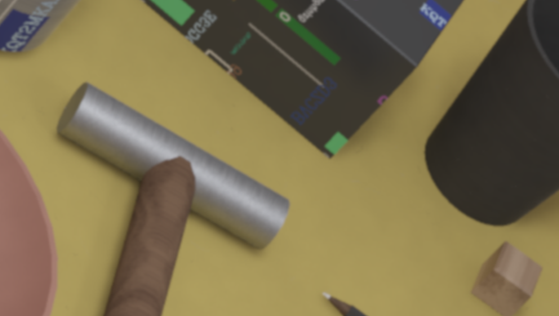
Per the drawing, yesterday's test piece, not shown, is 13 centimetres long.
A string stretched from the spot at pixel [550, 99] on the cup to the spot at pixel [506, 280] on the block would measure 9 centimetres.
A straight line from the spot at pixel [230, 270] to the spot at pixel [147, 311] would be 9 centimetres long.
